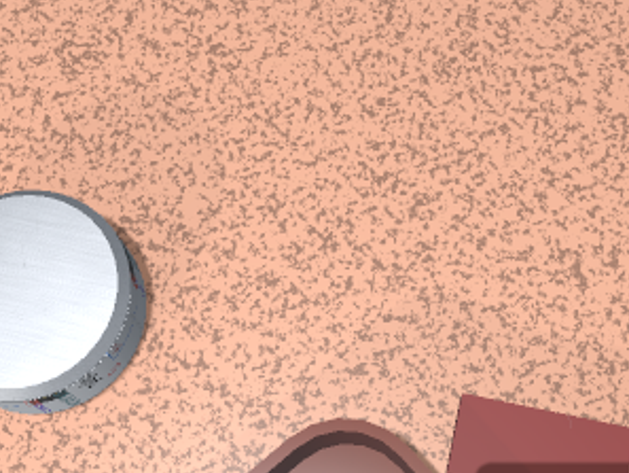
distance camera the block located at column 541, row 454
14.6 inches

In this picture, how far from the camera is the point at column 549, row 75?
17.5 inches

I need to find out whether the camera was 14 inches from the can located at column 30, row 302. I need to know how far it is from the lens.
15.3 inches

